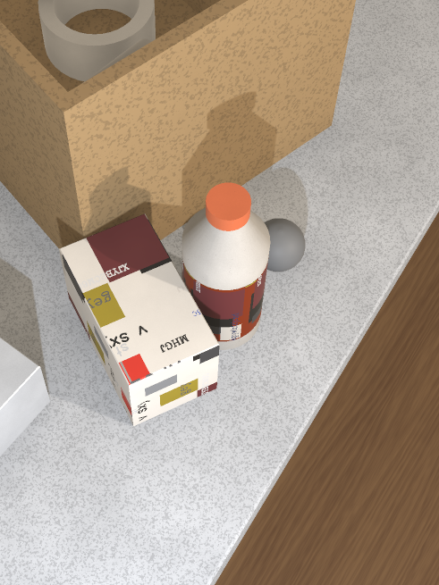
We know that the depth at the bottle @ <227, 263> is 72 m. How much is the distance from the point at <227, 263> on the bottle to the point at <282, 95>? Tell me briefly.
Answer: Estimated: 18 centimetres.
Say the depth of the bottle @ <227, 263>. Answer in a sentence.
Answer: 72 m can't be right. It looks like about 71.7 centimetres.
